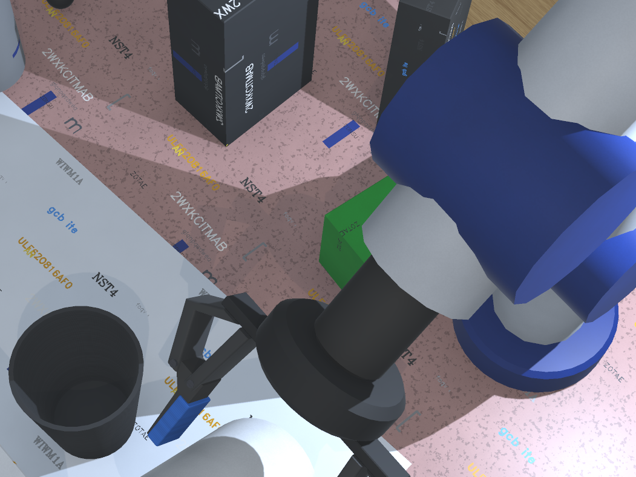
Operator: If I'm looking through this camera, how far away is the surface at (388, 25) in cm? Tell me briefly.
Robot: Relative to the camera, the surface at (388, 25) sits at a depth of 103.3 centimetres.
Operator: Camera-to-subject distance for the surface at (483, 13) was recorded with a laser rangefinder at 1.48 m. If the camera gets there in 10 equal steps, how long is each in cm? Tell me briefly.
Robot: That would be 14.8 centimetres.
